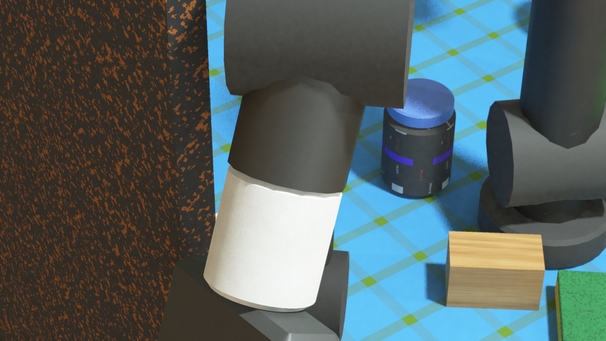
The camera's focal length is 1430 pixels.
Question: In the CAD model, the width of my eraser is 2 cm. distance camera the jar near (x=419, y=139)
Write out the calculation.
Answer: Real span ≈ 11.4 cm
Endpoints: (415, 196), (421, 78)
Apparent span = √((421 - 415)² + (196 - 78)²) = 118 px
Depth = focal length × real span / apparent span = 1430 × 11.4 / 118 = 138.2 cm
